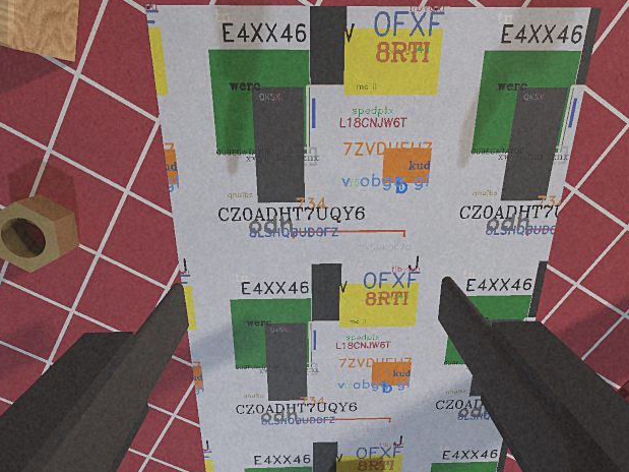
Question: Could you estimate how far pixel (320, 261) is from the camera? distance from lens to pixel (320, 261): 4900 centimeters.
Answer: That 4900 centimeters doesn't fit this picture. I'd estimate 20.8 centimeters.

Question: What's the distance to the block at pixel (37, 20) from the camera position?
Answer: 14.3 centimeters

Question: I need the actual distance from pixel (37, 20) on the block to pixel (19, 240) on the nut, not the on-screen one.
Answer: 10.9 centimeters

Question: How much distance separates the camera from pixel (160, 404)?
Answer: 23.7 centimeters

